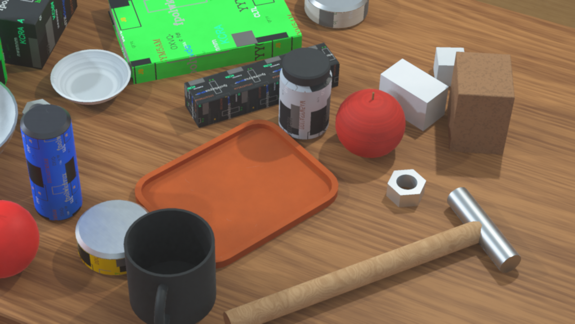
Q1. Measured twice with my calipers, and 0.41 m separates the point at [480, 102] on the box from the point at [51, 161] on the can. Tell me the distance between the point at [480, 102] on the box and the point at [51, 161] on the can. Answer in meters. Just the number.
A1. 0.41

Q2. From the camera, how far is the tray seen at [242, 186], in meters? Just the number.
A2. 1.18

